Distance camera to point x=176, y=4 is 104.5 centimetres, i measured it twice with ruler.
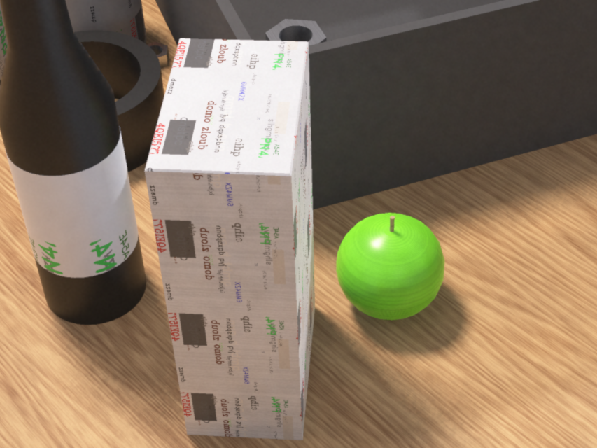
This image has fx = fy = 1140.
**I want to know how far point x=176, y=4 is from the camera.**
104.5 centimetres

